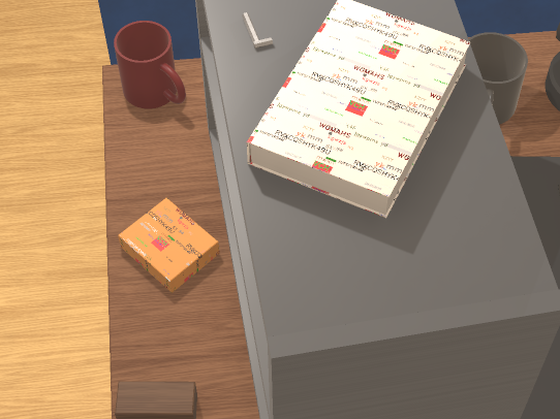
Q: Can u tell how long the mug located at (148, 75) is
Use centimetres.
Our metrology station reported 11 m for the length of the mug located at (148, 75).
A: I think there's been a mix-up: it looks like 10.6 centimeters, not 11 m.
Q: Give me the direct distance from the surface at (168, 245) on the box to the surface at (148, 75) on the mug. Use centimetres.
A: ~22.3 centimeters
